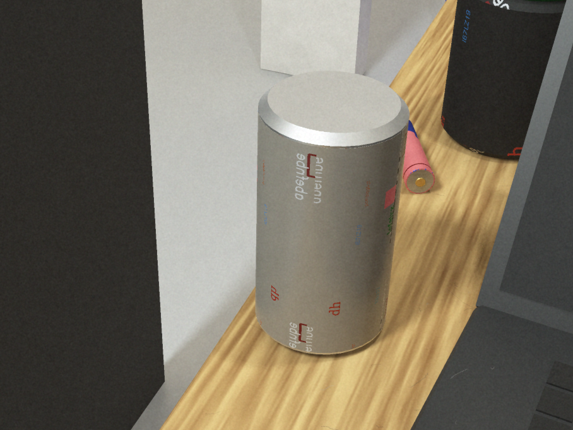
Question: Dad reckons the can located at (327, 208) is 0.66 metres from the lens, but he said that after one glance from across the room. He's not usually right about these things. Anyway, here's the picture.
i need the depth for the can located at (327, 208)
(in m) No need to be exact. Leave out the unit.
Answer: 0.4

